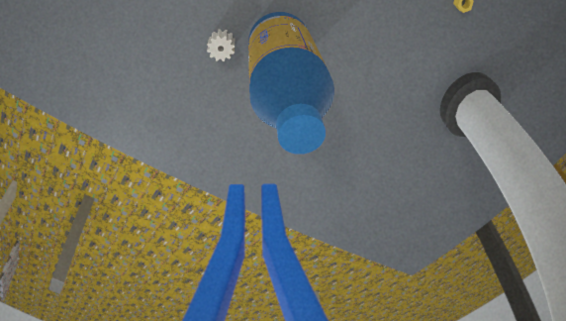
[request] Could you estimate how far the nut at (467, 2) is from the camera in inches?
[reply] 12.1 inches from the camera.
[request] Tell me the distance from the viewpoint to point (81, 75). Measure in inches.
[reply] Its depth is about 12.9 inches.
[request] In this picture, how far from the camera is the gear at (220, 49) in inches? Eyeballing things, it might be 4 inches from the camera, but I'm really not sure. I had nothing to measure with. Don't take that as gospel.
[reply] Maybe 12.5 inches.
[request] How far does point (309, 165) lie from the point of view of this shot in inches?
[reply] Point (309, 165) sits about 17.7 inches away.
